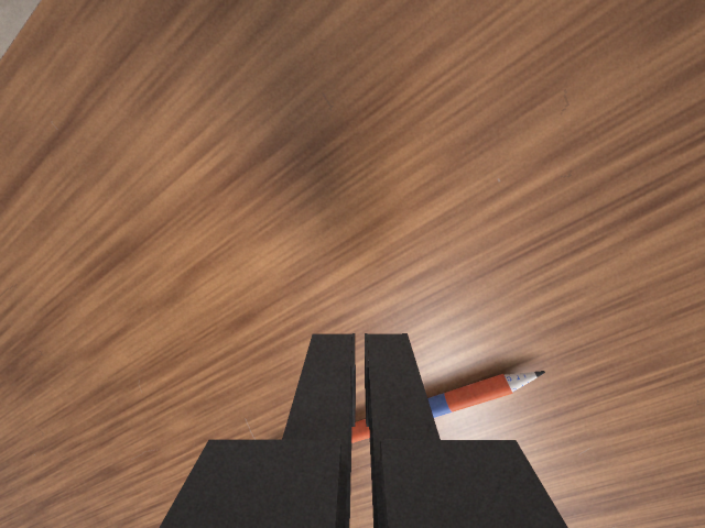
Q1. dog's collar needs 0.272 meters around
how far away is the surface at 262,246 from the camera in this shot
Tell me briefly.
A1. About 0.126 meters.

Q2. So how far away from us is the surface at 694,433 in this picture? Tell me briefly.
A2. 0.142 meters from the camera.

